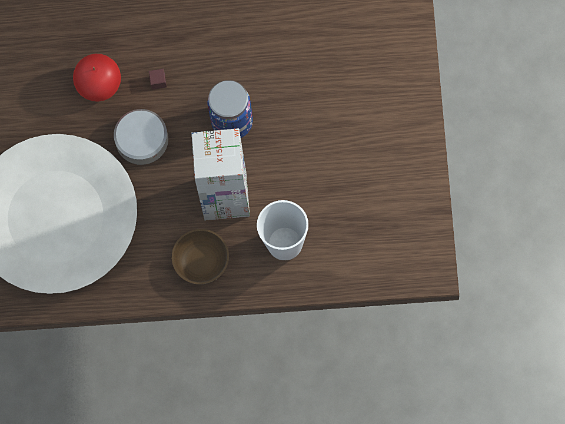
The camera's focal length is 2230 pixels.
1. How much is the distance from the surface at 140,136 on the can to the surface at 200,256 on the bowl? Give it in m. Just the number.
0.21
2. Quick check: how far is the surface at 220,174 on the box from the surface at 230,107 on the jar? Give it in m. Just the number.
0.18
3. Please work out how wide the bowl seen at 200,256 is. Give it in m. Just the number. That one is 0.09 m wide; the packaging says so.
0.09
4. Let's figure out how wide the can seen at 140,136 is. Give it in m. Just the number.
0.08
